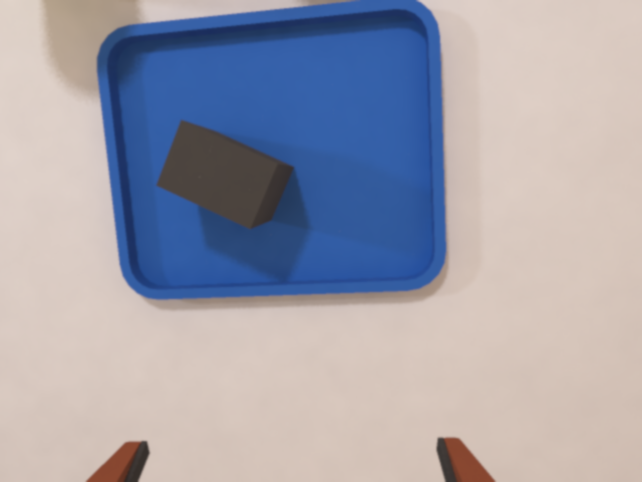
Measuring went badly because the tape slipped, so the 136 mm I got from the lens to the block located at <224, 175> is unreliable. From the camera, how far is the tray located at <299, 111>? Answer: 339 mm
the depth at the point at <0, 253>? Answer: 383 mm
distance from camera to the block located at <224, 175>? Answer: 287 mm
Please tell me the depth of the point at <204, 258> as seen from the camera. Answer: 361 mm
